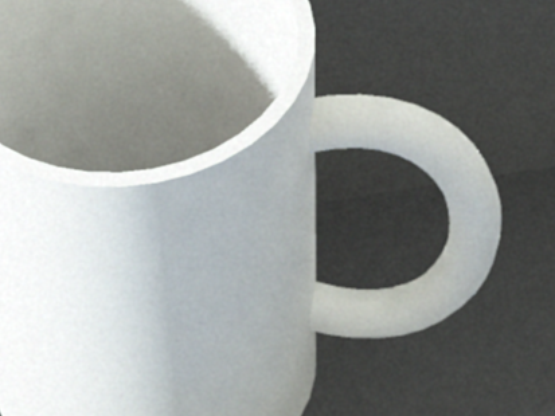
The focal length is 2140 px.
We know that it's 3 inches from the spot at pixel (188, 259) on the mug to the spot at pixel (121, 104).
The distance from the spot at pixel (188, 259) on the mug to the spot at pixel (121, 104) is 3 inches.
